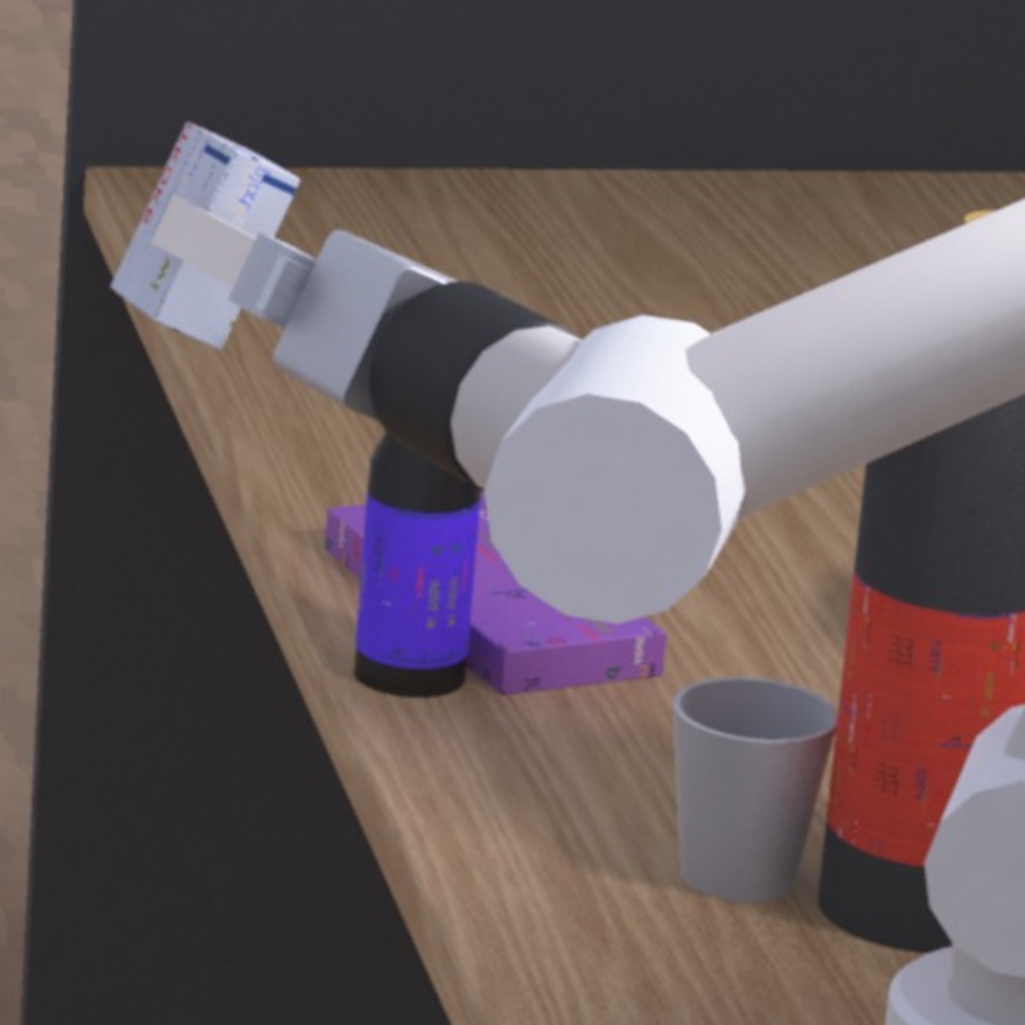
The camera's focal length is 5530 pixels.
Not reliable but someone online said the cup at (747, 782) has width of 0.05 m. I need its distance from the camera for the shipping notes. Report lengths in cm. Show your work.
Real span ≈ 6.0 cm
Opposite edges: (677, 789), (819, 789)
Span in the image = 819 - 677 = 142 px
Depth = focal length · real span / span in the image = 5530 · 6.0 / 142 = 233.7 cm
